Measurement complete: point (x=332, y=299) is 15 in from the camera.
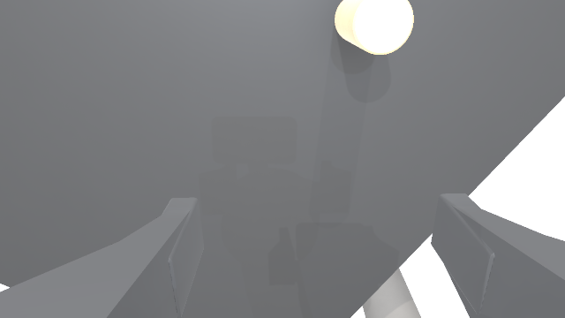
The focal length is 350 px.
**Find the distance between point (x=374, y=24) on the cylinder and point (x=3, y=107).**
11.9 in.

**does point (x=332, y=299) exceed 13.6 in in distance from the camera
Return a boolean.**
True

